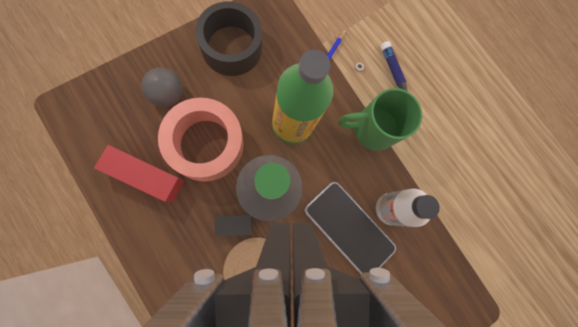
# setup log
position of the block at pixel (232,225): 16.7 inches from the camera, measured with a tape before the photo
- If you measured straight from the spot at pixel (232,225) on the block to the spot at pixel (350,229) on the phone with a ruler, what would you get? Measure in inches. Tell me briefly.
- I get 6.4 inches.
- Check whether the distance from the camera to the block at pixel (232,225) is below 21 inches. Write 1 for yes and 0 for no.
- 1
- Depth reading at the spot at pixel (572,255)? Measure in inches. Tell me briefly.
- That's 18.9 inches.
